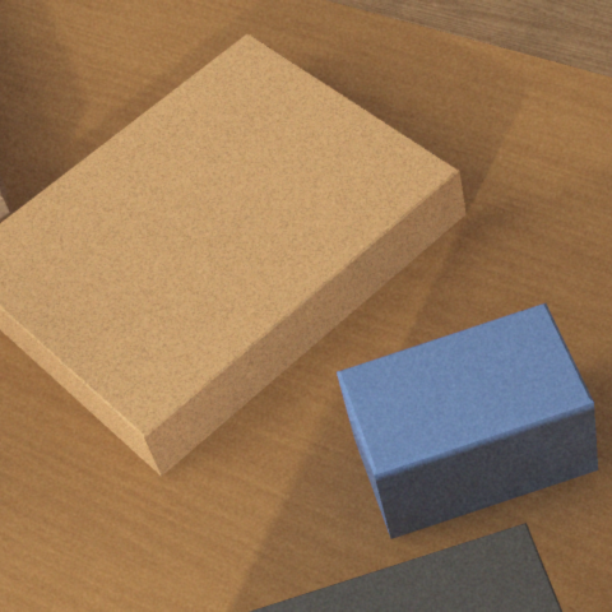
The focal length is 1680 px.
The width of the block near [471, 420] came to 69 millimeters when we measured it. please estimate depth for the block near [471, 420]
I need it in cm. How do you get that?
Physical size ≈ 6.9 cm, as given
Edges: (360, 456), (583, 382)
Size in pixels = √((583 − 360)² + (456 − 382)²) = 235 px
Distance from the camera = focal length × physical size ÷ size in pixels = 1680 × 6.9 ÷ 235 = 49.3 cm
